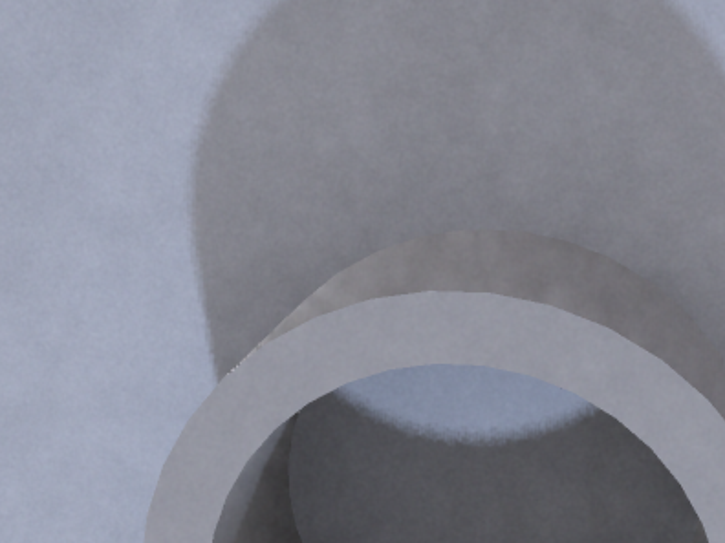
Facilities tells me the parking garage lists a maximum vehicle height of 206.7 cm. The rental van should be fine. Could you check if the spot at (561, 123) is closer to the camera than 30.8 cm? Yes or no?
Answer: yes
